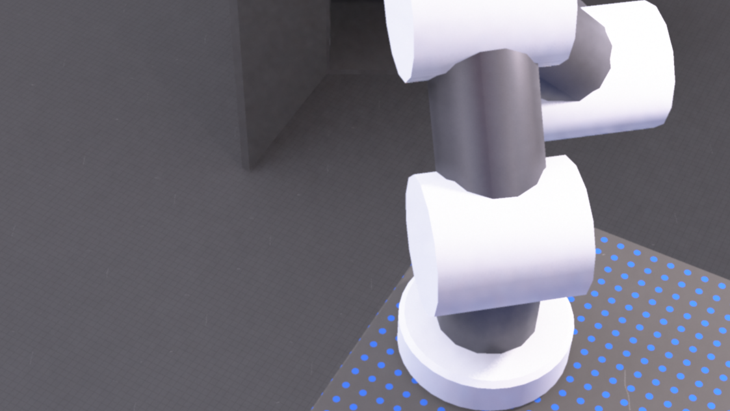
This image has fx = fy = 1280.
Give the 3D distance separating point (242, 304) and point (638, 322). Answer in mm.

Around 1017 millimeters

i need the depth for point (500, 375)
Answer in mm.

Around 891 millimeters

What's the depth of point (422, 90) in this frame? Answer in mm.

Around 2241 millimeters

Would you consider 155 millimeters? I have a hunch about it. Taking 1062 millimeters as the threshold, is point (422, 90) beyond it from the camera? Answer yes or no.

Yes

